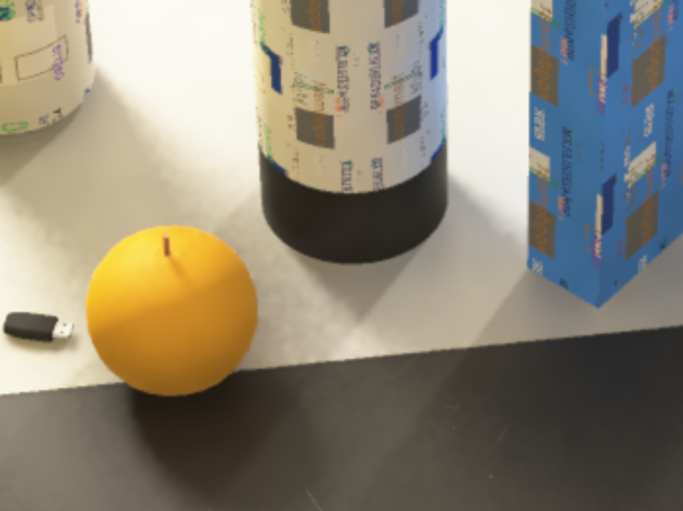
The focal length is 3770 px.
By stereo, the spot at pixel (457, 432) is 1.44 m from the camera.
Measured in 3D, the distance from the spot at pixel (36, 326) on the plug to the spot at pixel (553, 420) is 0.21 m.
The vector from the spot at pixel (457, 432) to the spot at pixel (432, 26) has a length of 0.16 m.
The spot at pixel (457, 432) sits 1.44 m from the camera.
